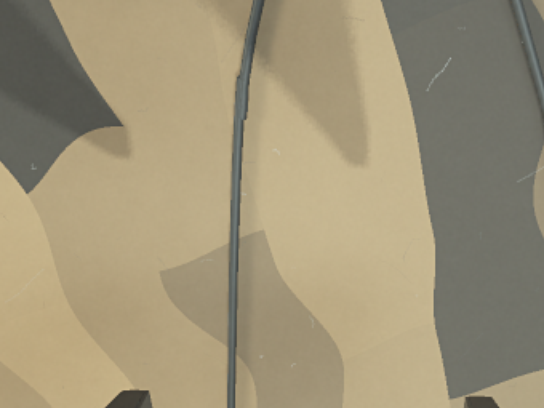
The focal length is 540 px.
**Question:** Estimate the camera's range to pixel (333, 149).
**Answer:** About 17.1 cm

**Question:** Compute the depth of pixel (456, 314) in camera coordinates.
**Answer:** About 18.5 cm

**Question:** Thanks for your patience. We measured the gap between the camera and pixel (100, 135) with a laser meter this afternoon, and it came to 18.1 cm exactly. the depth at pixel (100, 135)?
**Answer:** 18.1 cm

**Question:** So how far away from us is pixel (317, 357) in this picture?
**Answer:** About 20 cm

